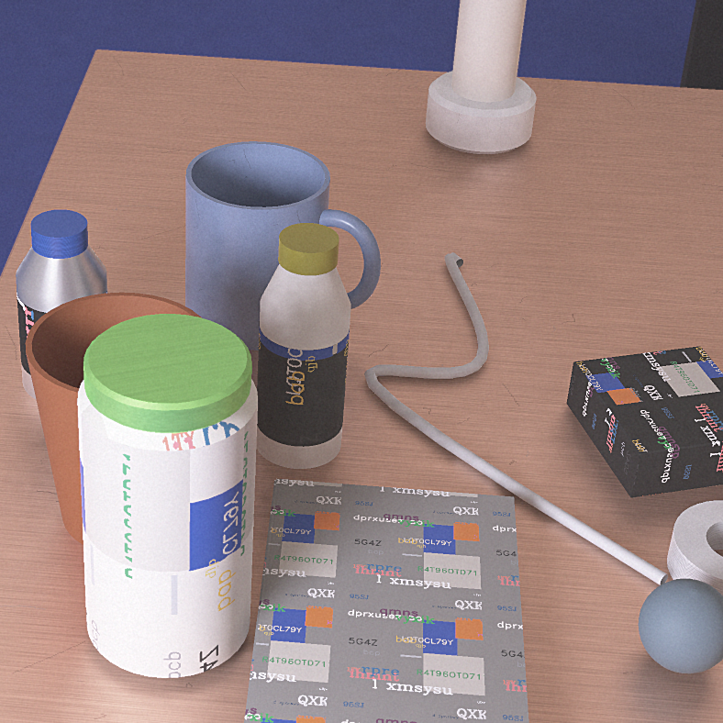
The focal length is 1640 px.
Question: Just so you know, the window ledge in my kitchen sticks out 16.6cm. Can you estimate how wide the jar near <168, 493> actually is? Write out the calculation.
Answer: Depth ≈ 70.0 cm
Edge pixels: (82, 495), (253, 495)
Apparent size = 253 - 82 = 171 px
Real size = depth * apparent size / focal length = 70.0 * 171 / 1640 = 7.3 cm
